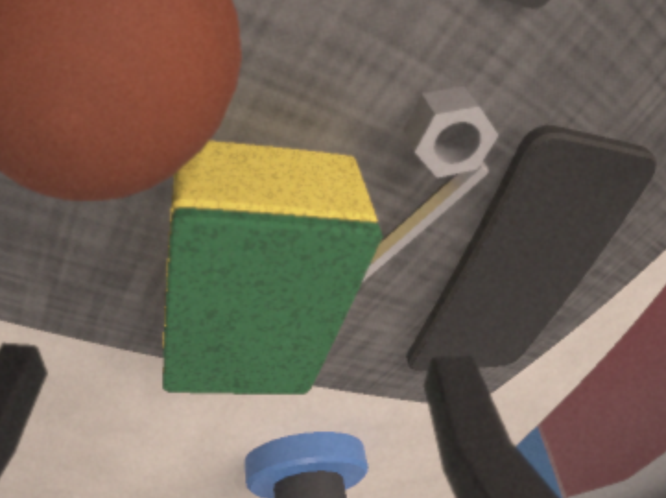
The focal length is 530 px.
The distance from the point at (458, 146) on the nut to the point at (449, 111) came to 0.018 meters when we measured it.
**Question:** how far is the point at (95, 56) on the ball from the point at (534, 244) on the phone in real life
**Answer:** 0.155 meters

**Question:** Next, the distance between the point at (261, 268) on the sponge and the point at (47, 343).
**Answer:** 0.114 meters

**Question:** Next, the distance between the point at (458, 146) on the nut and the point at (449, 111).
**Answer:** 0.018 meters

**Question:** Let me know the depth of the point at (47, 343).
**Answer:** 0.18 meters

